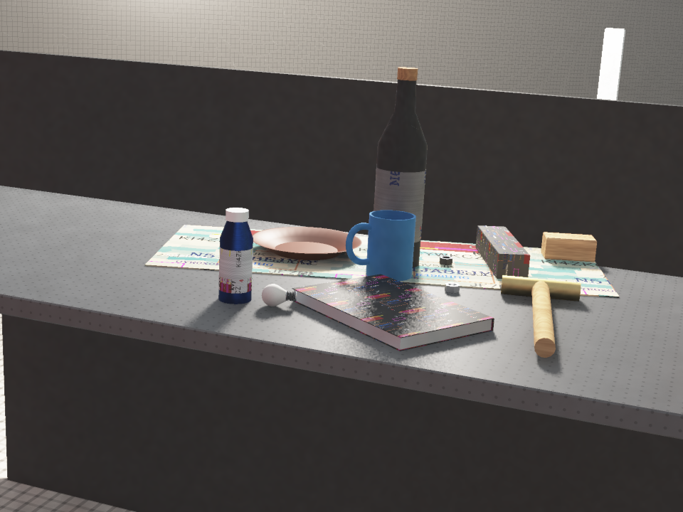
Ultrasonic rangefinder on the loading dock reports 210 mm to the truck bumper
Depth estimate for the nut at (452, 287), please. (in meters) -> Somewhere near 1.44 metres.
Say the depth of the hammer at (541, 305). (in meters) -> Roughly 1.32 metres.
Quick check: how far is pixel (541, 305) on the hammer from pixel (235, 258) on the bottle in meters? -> Around 0.4 metres.
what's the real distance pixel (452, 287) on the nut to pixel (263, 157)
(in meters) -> roughly 0.85 metres
